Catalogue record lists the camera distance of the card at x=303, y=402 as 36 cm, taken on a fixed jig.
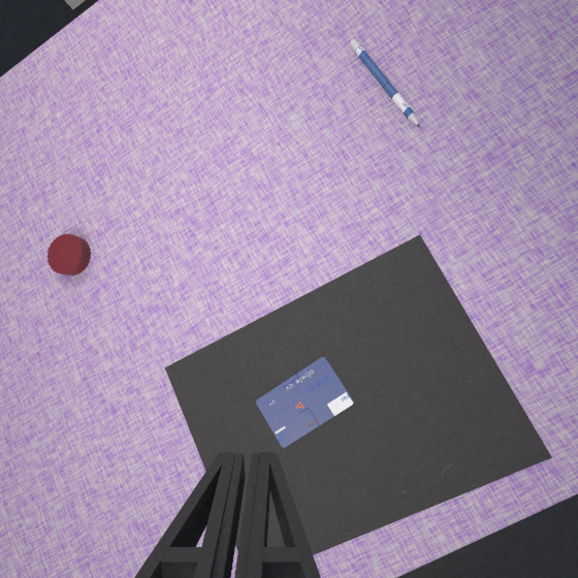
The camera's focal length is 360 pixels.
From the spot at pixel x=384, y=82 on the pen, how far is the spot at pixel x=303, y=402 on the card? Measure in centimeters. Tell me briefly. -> Straight line: 33.7 cm.
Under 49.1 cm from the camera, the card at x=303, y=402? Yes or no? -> yes
